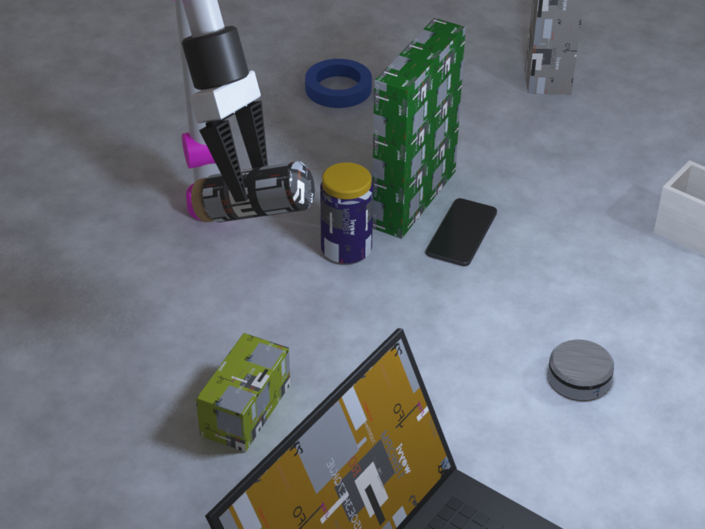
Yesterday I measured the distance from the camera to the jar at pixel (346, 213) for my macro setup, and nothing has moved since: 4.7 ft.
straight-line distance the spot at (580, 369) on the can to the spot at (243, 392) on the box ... 1.1 ft
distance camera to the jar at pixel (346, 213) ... 4.7 ft
